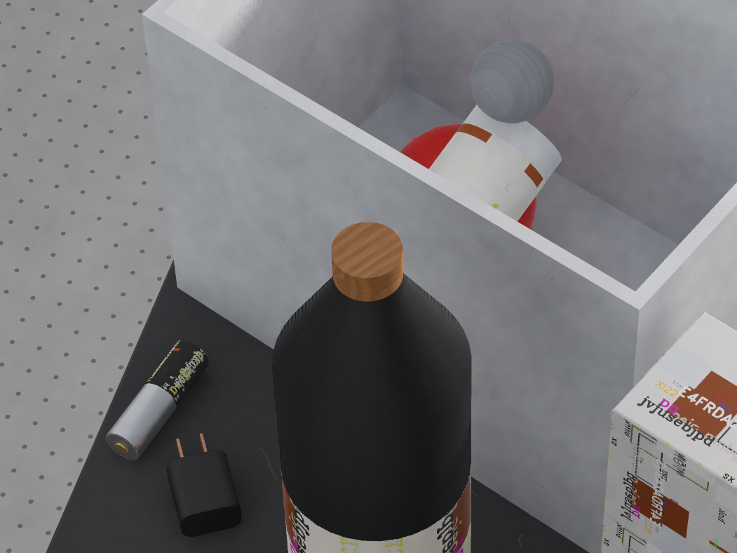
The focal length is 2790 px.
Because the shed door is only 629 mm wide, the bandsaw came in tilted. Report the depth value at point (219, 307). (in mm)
1531
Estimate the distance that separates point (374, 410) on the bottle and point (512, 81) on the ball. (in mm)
269
